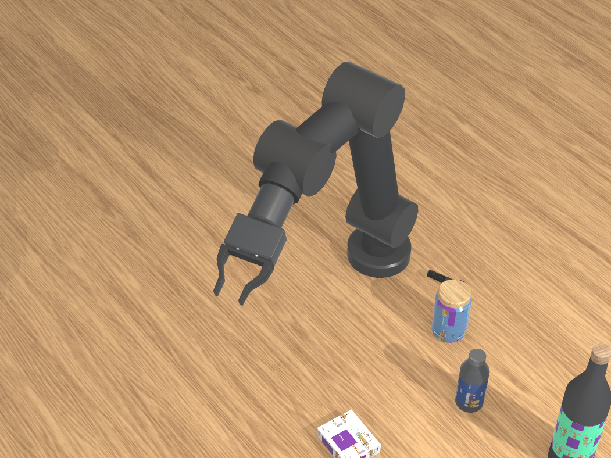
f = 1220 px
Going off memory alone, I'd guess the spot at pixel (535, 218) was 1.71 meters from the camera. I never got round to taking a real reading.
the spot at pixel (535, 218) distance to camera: 2.55 meters
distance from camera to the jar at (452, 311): 2.24 meters
